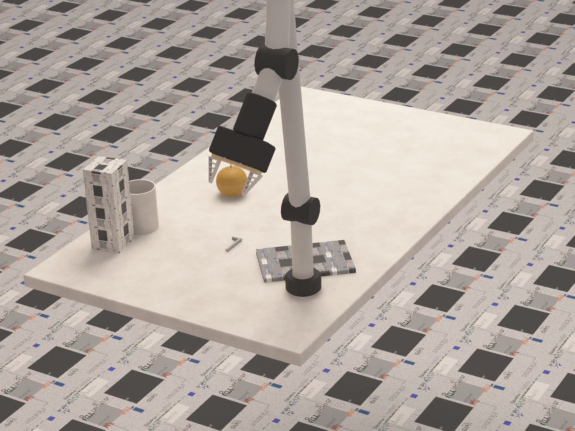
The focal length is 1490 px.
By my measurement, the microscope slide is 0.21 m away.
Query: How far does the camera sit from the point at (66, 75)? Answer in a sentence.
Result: The camera sees the point at (66, 75) at a depth of 6.72 m.
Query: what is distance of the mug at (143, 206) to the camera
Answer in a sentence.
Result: The range from the camera to the mug at (143, 206) is 3.3 m.
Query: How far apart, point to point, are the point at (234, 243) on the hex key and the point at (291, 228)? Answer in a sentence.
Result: In the real scene, the point at (234, 243) on the hex key and the point at (291, 228) are separated by 0.28 m, point to point.
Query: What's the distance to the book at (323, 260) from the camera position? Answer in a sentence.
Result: The book at (323, 260) has a depth from the camera of 3.17 m.
